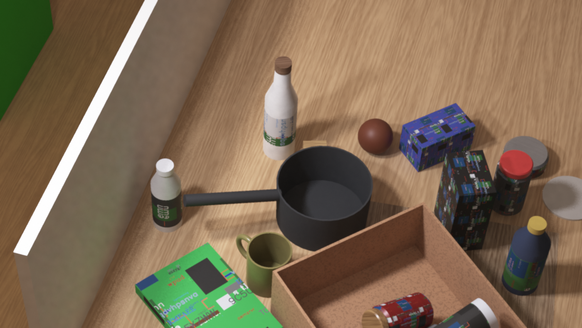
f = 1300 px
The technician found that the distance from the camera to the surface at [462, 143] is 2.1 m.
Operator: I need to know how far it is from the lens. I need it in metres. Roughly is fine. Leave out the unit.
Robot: 2.1
